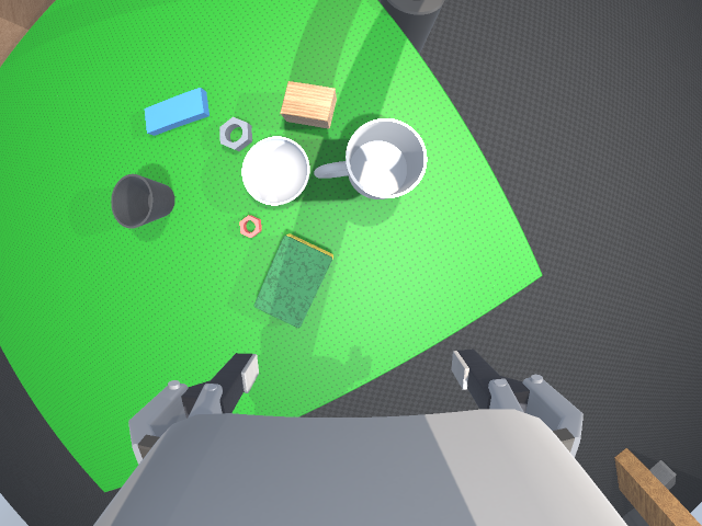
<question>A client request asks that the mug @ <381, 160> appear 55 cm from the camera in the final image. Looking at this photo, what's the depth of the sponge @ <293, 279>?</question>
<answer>Approx. 44 cm.</answer>
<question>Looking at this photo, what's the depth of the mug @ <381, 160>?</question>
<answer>Approx. 43 cm.</answer>
